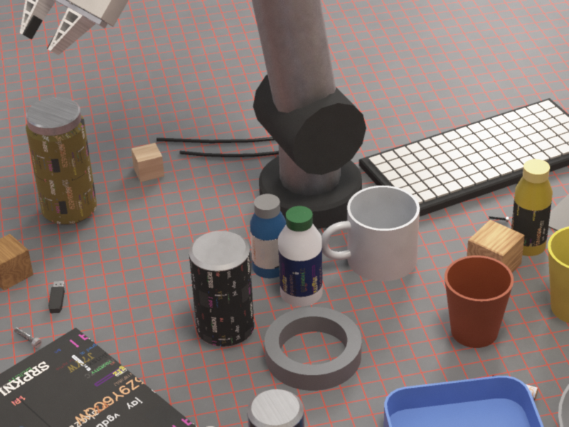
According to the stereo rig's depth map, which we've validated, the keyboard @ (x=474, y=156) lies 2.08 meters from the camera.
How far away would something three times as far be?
6.24 meters
